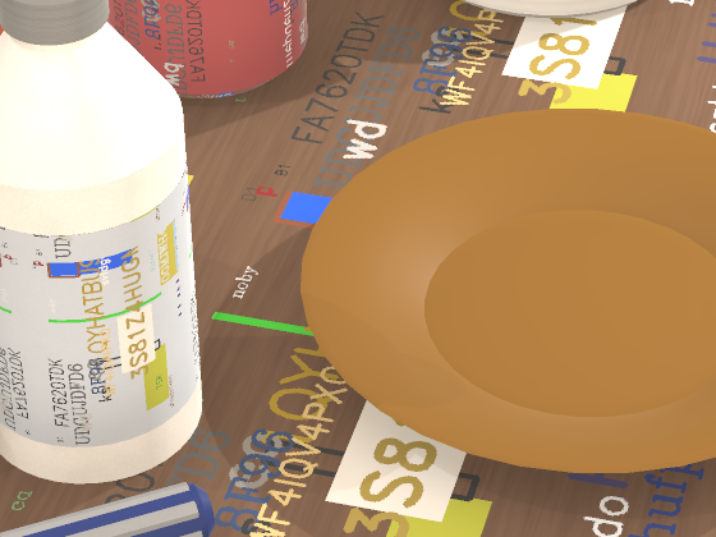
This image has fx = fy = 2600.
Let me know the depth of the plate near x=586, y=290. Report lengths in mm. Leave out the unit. 846
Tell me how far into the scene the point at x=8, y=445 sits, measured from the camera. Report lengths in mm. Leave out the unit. 789
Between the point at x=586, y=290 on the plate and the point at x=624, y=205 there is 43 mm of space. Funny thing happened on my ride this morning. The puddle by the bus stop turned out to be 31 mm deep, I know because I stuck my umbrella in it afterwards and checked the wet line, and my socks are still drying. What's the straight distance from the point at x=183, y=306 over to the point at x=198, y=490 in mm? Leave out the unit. 51
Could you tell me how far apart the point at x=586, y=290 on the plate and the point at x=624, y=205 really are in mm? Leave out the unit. 43
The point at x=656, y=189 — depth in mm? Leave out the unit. 816
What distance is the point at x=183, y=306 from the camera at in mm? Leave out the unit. 714
